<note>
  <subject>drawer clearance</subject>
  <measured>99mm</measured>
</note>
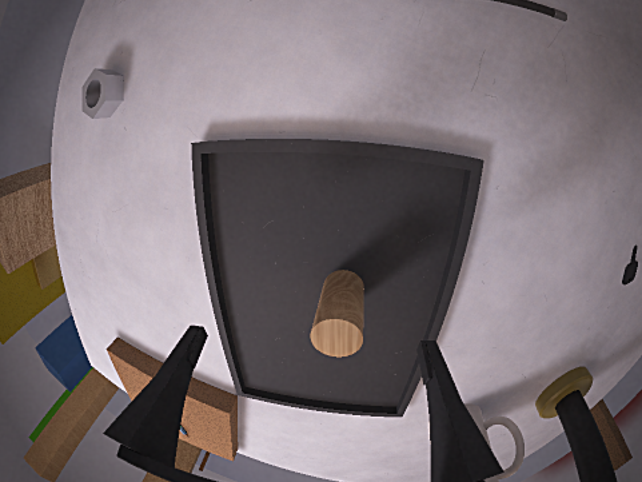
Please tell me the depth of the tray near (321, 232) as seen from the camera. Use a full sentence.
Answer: The camera is separated from the tray near (321, 232) by 172mm.
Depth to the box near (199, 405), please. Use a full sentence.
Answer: The distance from the camera to the box near (199, 405) is 251mm.
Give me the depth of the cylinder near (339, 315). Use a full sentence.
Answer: The camera sees the cylinder near (339, 315) at a depth of 134mm.
